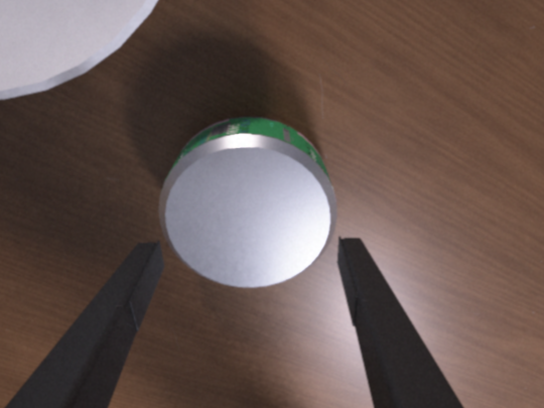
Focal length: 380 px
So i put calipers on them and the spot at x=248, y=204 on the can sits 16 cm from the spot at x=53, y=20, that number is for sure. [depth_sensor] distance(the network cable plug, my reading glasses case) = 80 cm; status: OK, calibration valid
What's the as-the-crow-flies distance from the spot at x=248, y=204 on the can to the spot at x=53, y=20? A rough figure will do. 16 cm, as you mentioned.
